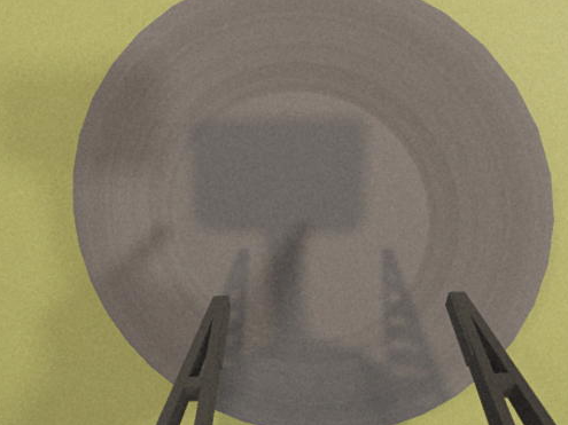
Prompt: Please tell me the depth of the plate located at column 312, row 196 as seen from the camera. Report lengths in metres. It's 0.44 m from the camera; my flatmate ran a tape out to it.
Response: 0.44

